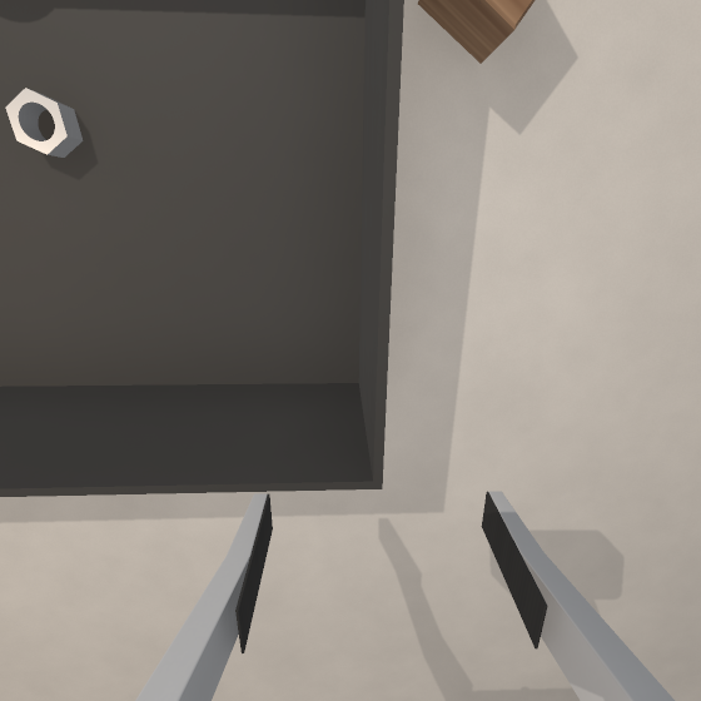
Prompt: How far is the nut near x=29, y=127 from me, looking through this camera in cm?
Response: 15

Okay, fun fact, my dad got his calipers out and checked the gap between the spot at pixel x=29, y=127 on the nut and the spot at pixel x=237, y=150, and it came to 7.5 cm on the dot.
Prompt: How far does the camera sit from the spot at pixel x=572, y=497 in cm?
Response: 22.3

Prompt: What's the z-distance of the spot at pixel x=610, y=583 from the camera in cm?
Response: 24.9

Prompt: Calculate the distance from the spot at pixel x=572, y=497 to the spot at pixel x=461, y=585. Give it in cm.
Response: 8.9

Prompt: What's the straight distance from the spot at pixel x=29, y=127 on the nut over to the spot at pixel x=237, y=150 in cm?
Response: 7.5

